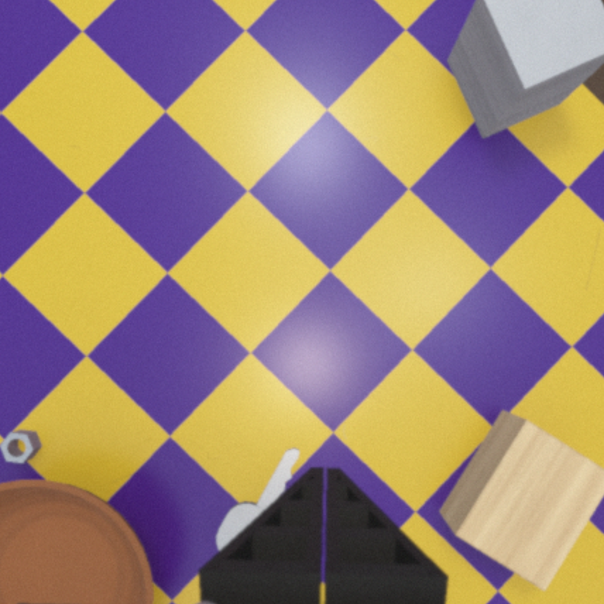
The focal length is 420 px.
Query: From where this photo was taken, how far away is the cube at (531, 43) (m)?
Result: ~0.164 metres.
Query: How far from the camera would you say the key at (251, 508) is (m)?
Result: ~0.191 metres.
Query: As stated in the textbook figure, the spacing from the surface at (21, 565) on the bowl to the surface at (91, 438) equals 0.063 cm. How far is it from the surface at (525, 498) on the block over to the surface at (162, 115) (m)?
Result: ~0.236 metres.
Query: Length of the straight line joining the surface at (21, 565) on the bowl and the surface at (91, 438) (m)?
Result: 0.063 cm can't be right. It looks like about 0.063 metres.
